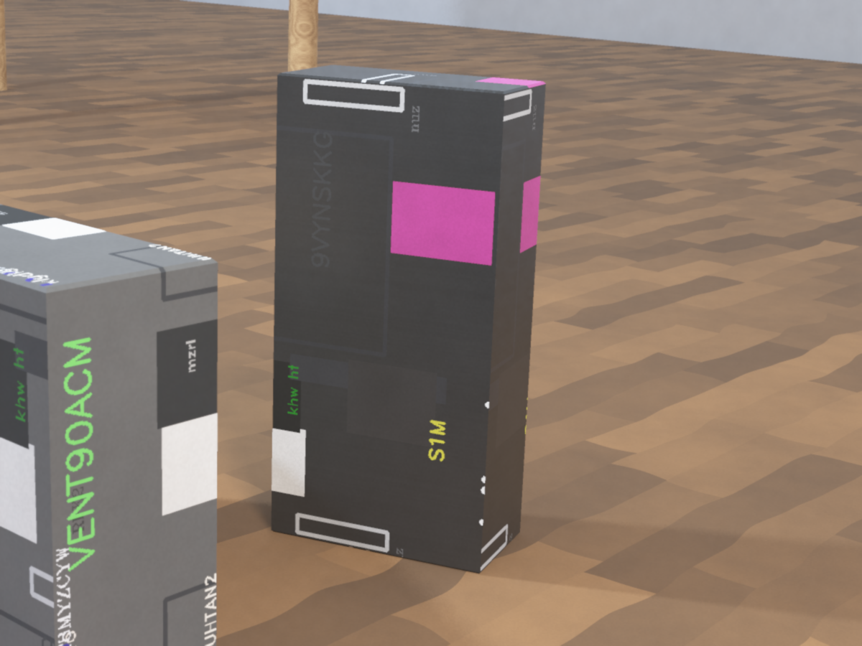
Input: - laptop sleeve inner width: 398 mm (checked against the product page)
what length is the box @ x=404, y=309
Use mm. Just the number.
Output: 176
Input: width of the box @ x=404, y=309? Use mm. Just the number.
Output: 94
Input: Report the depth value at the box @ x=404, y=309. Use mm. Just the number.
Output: 540
